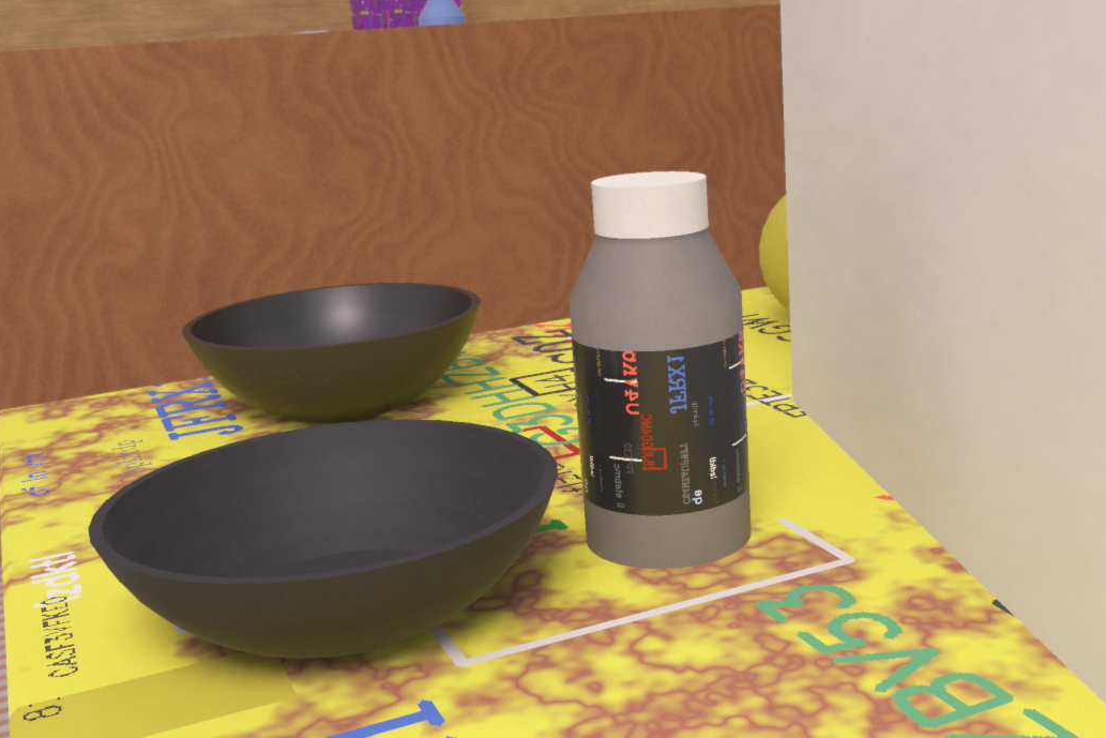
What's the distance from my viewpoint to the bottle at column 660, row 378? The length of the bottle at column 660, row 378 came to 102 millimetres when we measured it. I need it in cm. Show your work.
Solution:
Physical span = 10.2 cm (from the question)
Endpoints: (648, 172), (671, 568)
Span in the image = √((671 - 648)² + (568 - 172)²) = 397 px
Focal length ≈ 1340 px
Distance = focal length × physical span / span in the image = 1340 × 10.2 / 397 = 34.4 cm
